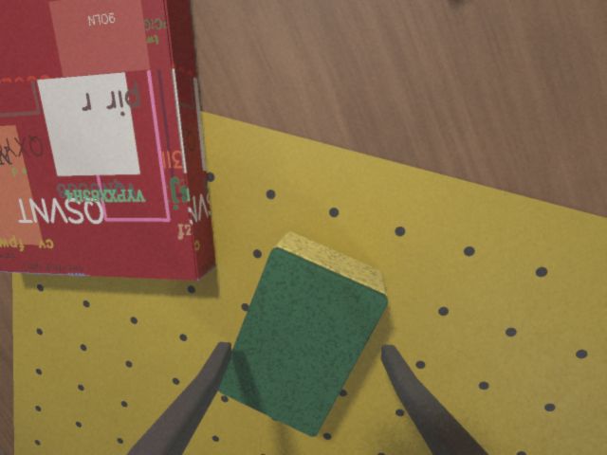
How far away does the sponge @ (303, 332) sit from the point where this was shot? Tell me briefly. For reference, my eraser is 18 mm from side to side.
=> Along the camera's viewing axis, the sponge @ (303, 332) is 166 mm out.
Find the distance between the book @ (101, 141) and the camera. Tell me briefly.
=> The camera sees the book @ (101, 141) at a depth of 176 mm.
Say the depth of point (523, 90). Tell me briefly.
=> In camera coordinates, point (523, 90) has a depth of 158 mm.
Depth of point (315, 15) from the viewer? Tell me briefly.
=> In camera coordinates, point (315, 15) has a depth of 166 mm.
